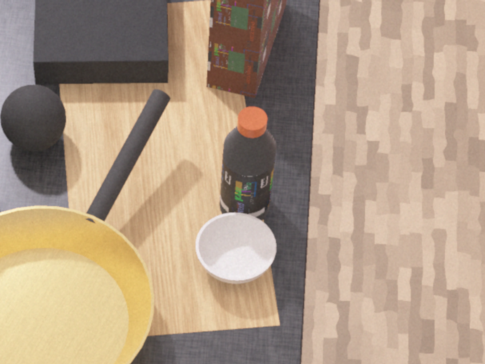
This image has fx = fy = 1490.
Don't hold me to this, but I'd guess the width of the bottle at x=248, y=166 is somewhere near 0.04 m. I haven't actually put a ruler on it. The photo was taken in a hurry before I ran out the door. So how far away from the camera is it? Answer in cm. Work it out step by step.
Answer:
Physical span ~ 5.4 cm
Edge pixels: (222, 159), (274, 165)
Span in the image = sqrt((274 - 222)**2 + (165 - 159)**2) = 52 px
Depth = focal length * physical span / span in the image = 1490 * 5.4 / 52 = 154.7 cm
